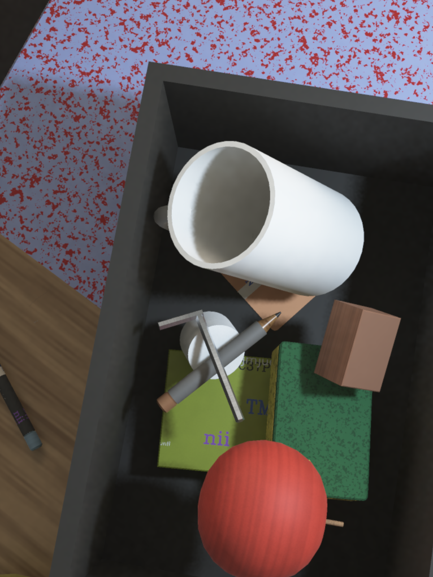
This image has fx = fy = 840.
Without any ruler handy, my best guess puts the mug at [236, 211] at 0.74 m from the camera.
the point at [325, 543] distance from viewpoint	0.543 m
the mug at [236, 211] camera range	0.52 m
